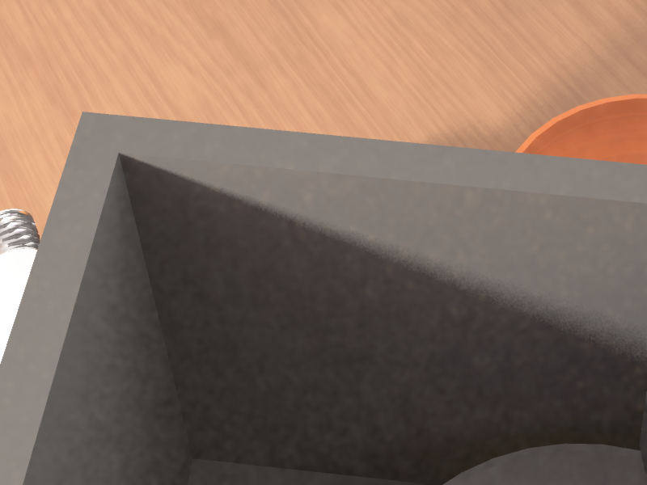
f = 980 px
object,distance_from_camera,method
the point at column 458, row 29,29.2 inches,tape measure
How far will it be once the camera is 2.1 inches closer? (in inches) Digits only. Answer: 27.1
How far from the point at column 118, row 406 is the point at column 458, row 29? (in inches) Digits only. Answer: 18.9
